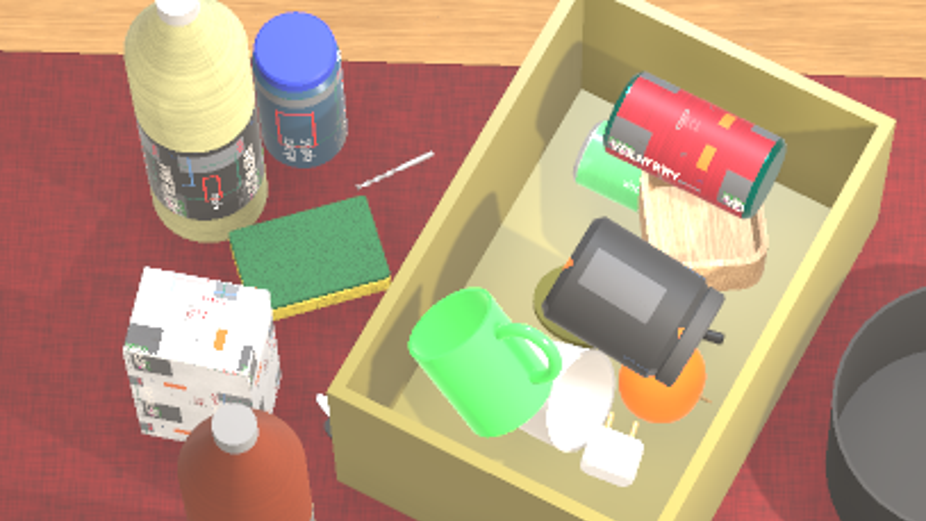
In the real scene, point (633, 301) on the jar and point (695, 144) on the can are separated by 0.14 m, point to point.
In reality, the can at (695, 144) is 0.06 m wide.
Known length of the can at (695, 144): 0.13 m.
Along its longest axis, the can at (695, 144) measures 0.13 m.
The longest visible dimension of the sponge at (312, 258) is 0.11 m.
